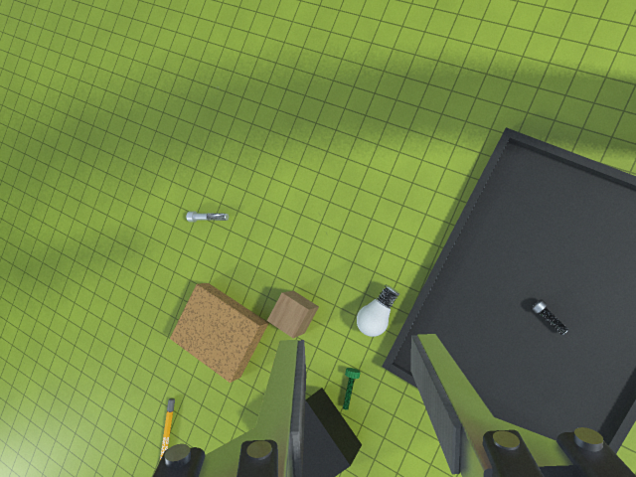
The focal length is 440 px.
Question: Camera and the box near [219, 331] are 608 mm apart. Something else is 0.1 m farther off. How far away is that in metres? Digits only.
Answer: 0.708

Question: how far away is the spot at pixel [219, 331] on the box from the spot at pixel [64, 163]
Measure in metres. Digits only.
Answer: 0.427

